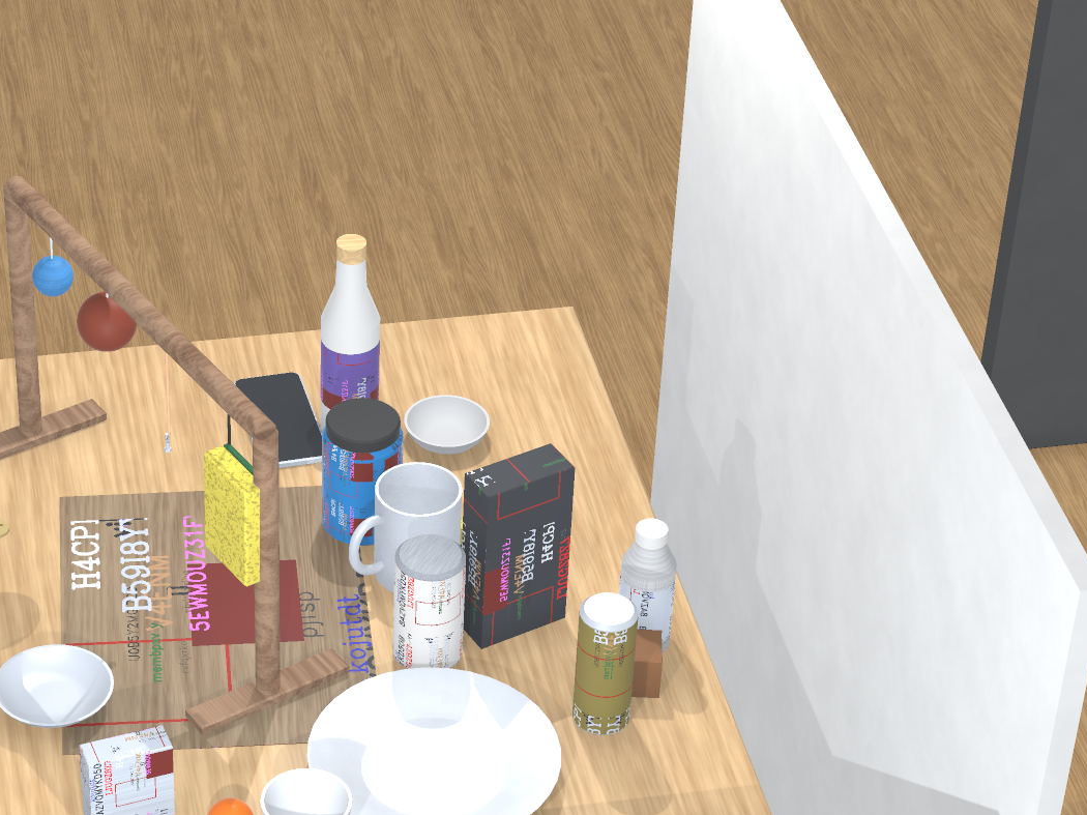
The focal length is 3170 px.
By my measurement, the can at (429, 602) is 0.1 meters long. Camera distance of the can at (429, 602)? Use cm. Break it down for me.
Real size ~ 10.0 cm, as given
Edges: (427, 666), (430, 534)
Size in pixels = sqrt((430 - 427)**2 + (666 - 534)**2) = 132 px
Distance = focal length * real size / size in pixels = 3170 * 10.0 / 132 = 240.2 cm
